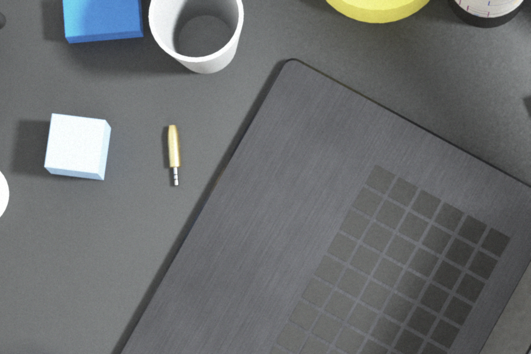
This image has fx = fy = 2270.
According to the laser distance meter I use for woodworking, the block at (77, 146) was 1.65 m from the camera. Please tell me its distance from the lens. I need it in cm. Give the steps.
Distance from the camera = 165.0 cm, as given
There's nothing to calculate: the depth is 165.0 cm.
